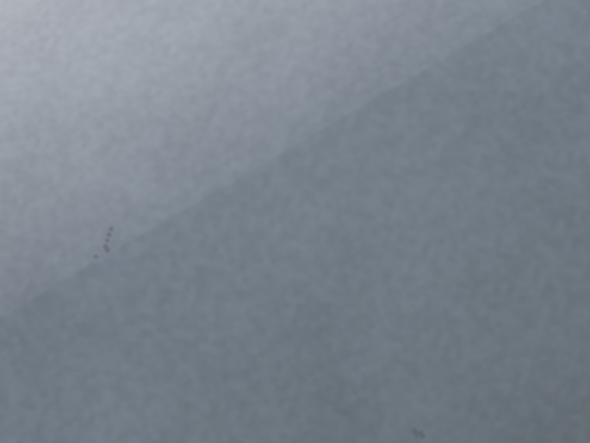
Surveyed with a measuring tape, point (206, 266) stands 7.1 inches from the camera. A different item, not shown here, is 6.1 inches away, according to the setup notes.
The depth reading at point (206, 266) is 7.1 inches.
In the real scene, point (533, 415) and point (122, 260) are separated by 1.2 inches, point to point.
